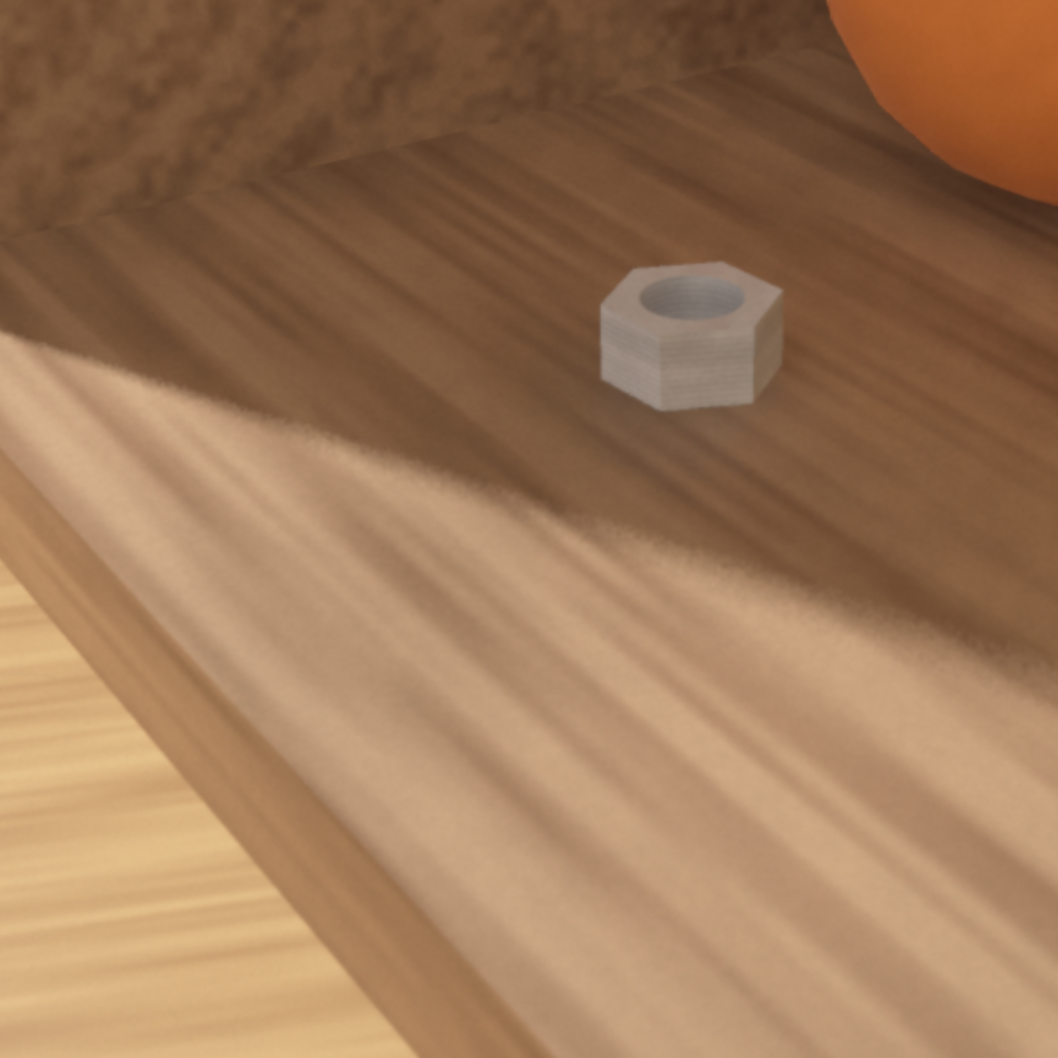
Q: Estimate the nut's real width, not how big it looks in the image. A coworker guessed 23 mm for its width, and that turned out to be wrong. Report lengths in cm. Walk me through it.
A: Depth ≈ 24.9 cm
Endpoints: (601, 337), (780, 337)
Size in pixels = 780 - 601 = 179 px
Focal length ≈ 2510 px
Real size = depth · size in pixels / focal length = 24.9 · 179 / 2510 = 1.8 cm
